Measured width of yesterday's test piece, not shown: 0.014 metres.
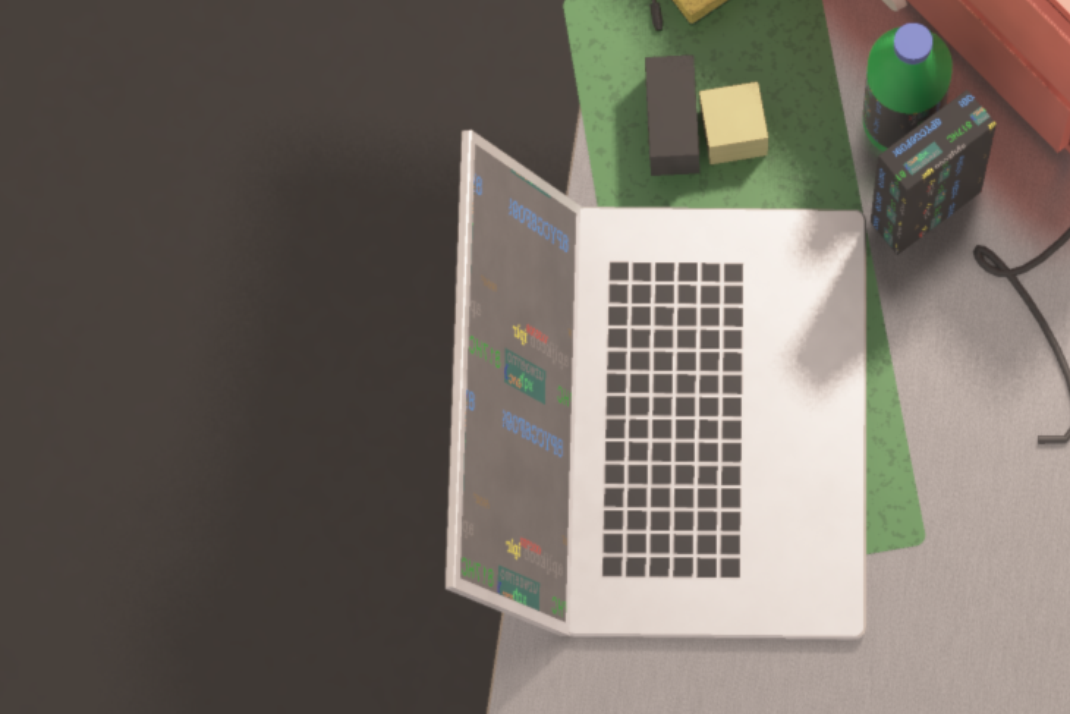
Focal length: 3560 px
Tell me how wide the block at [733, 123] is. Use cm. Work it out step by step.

Depth ~ 294.7 cm
Edge pixels: (705, 128), (762, 118)
Span in the image = sqrt((762 - 705)**2 + (128 - 118)**2) = 58 px
Physical span = depth * span in the image / focal length = 294.7 * 58 / 3560 = 4.8 cm
